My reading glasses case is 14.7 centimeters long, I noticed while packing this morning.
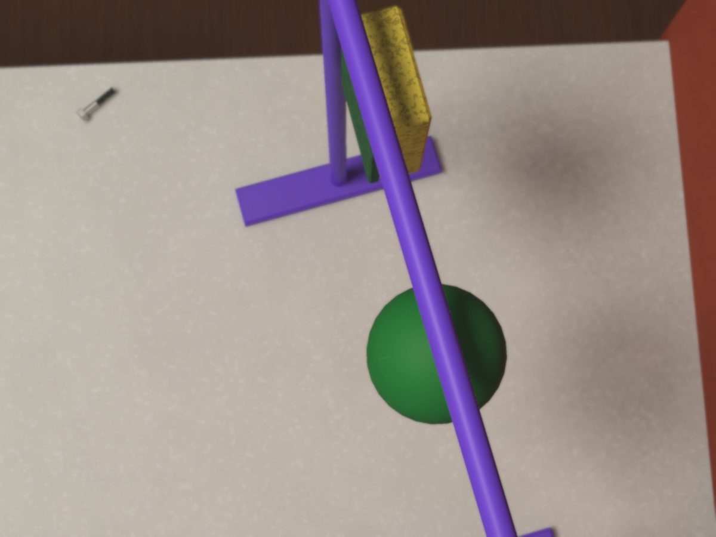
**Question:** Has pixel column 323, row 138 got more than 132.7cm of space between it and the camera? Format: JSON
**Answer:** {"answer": false}

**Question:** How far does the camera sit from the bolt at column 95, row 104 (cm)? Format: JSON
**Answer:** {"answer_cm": 92.2}

